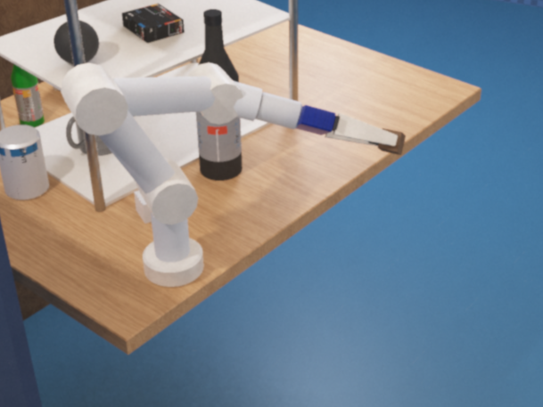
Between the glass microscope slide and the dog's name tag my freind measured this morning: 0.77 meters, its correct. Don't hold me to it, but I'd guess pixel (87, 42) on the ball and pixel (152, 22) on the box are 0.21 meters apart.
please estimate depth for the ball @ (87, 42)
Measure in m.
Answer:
approximately 1.54 meters
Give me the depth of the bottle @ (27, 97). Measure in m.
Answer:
approximately 1.78 meters
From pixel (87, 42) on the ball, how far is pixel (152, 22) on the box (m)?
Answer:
approximately 0.16 meters
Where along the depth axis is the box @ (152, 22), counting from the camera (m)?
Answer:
approximately 1.65 meters
